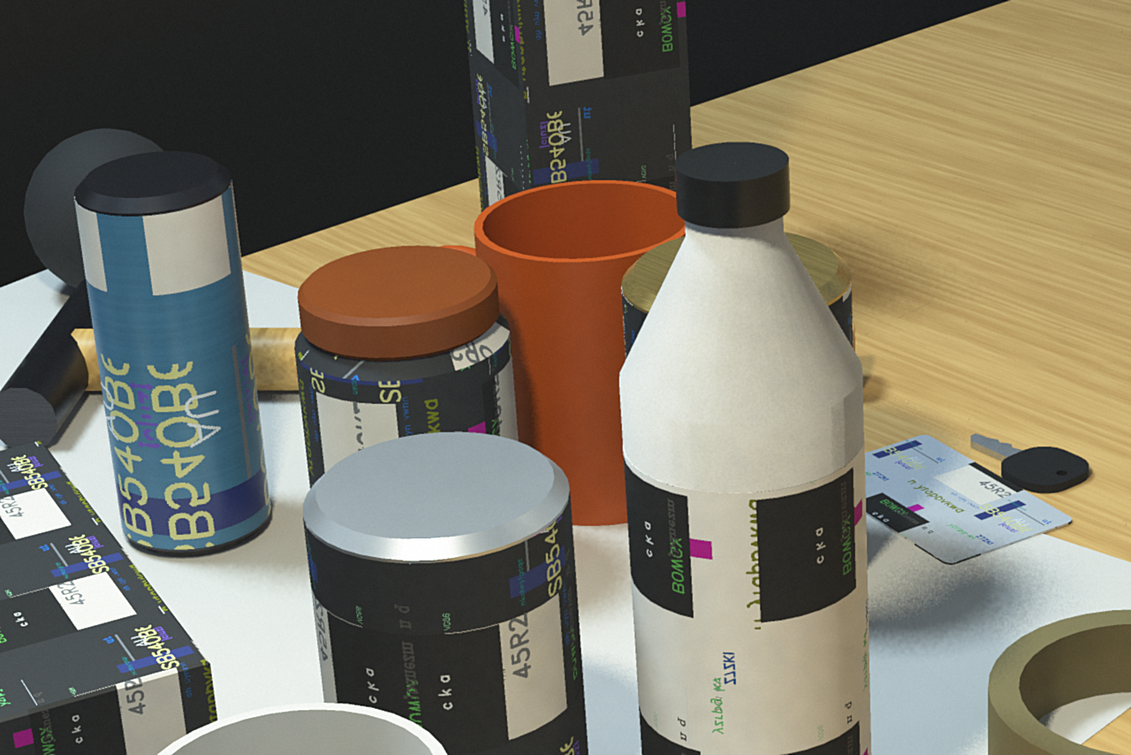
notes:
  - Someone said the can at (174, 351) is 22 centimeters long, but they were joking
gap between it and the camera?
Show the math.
Real size ~ 14.0 cm
Edge pixels: (148, 153), (205, 554)
Size in pixels = sqrt((205 - 148)**2 + (554 - 153)**2) = 405 px
Focal length ~ 2830 px
Distance = focal length * real size / size in pixels = 2830 * 14.0 / 405 = 97.8 cm
